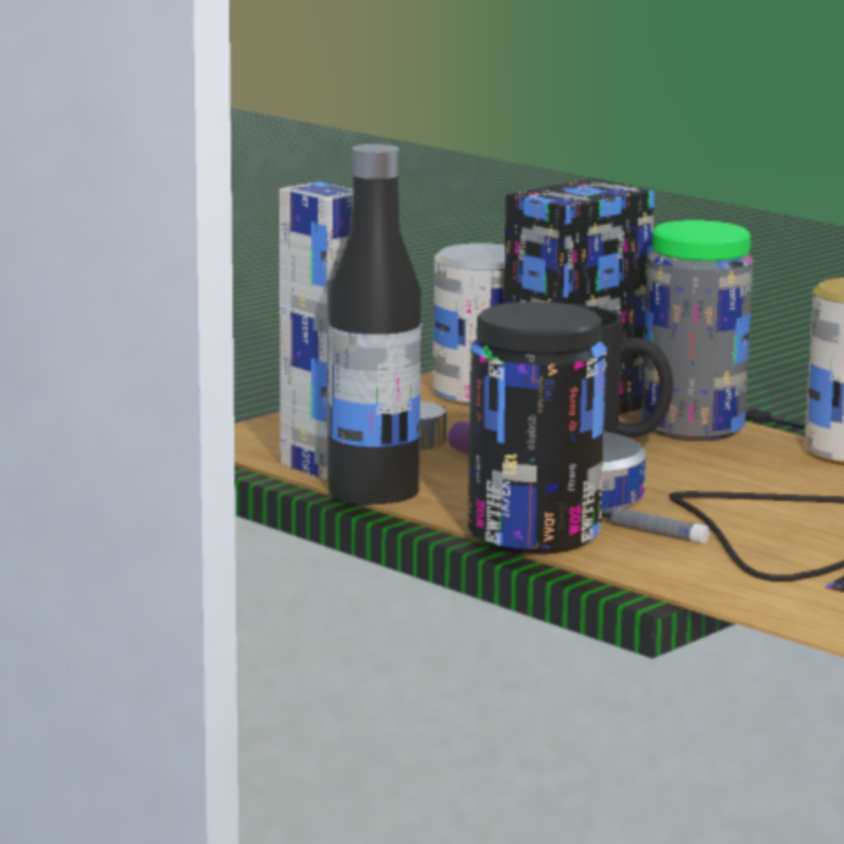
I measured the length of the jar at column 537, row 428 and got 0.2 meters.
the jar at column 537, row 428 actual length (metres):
0.2
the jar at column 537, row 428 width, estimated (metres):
0.11
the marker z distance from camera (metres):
2.08
